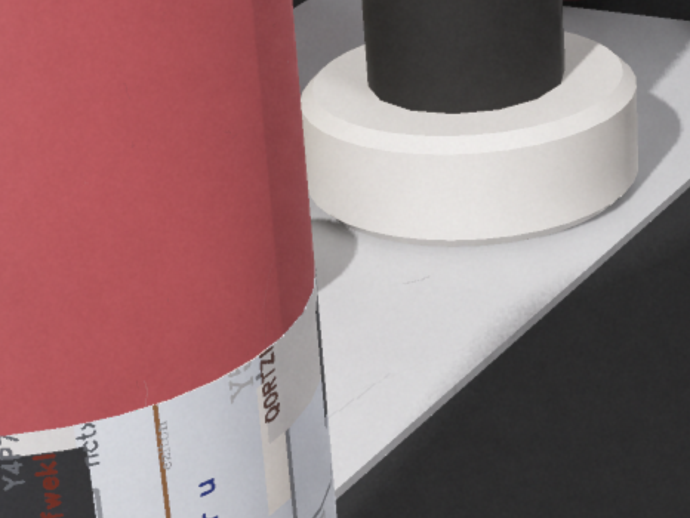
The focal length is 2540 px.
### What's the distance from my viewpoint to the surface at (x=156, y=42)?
0.326 m.

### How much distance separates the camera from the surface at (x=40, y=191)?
0.326 m.

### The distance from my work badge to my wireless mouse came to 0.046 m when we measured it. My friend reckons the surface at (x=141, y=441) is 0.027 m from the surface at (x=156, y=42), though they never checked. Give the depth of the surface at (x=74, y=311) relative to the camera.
0.334 m.

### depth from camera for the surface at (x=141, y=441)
0.345 m.

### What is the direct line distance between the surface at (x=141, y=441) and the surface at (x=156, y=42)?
0.056 m.

